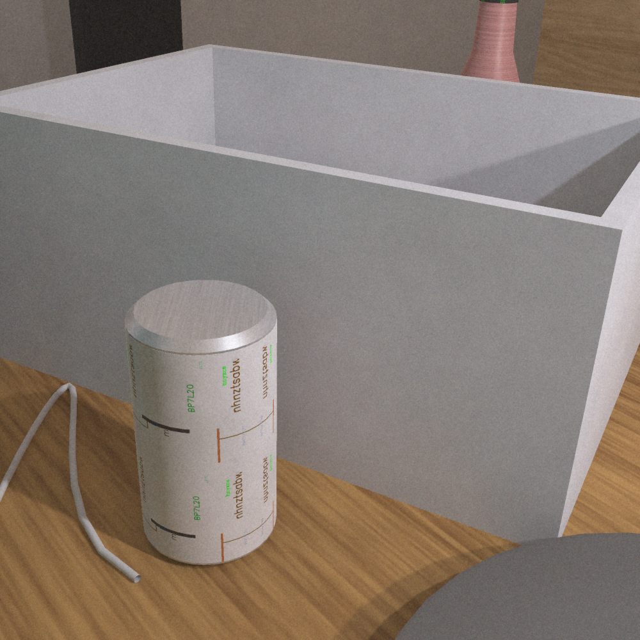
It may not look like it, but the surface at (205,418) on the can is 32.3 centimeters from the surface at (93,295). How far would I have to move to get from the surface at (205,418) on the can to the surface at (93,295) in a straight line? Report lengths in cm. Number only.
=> 32.3
